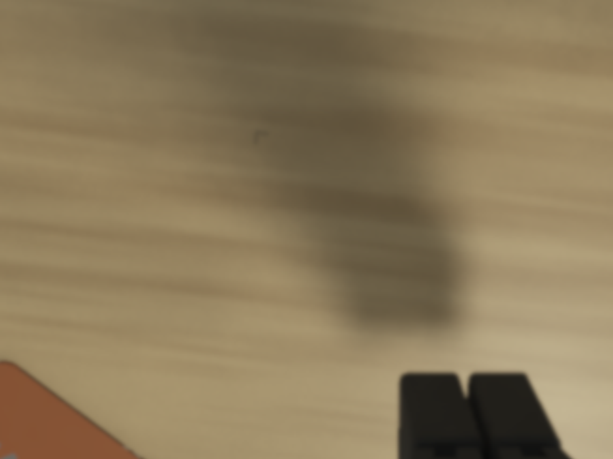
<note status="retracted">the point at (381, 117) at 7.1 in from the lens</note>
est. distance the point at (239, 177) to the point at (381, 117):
0.9 in
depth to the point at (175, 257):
5 in
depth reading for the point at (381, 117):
4.7 in
